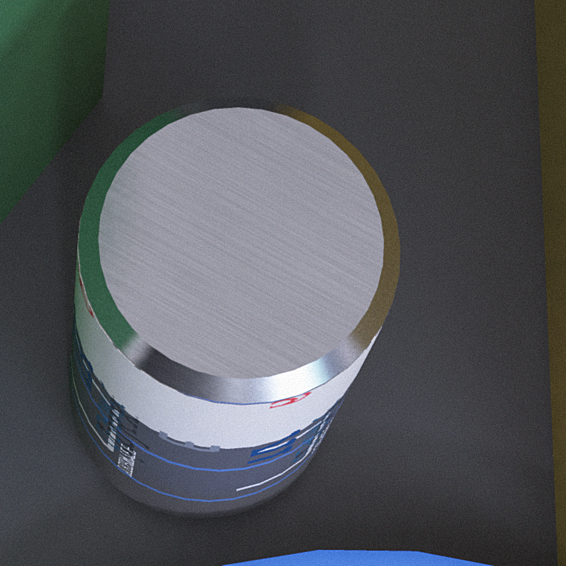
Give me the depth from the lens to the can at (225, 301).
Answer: 44.6cm
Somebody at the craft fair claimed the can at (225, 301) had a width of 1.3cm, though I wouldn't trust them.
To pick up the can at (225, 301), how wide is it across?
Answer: 6.5cm
